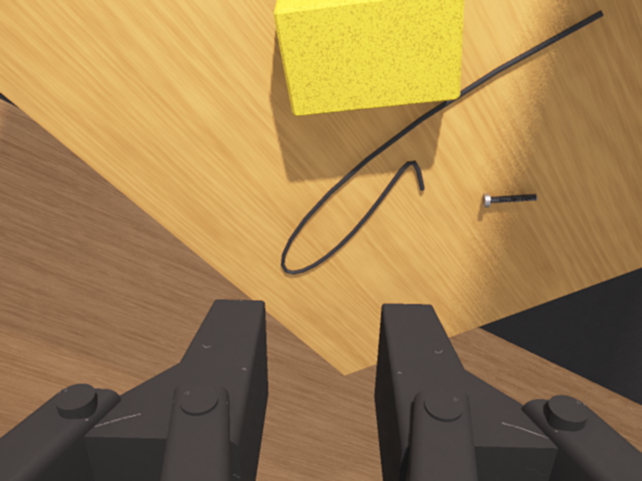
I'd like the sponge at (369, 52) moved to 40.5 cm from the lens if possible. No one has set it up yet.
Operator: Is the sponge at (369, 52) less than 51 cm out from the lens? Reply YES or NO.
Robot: YES
